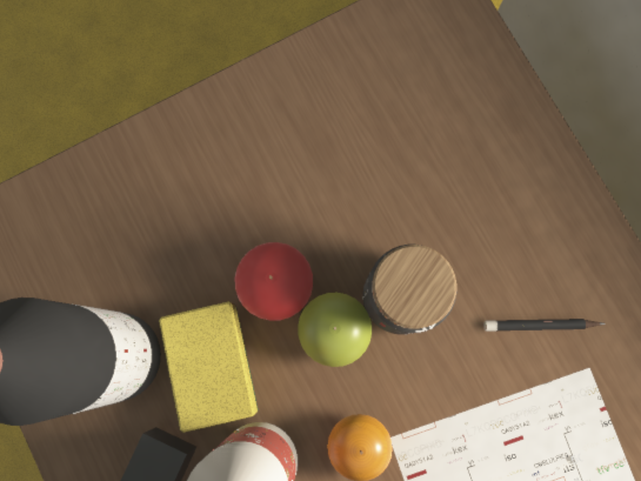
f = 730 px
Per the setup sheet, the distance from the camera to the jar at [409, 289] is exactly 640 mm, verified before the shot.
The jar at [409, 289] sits 640 mm from the camera.
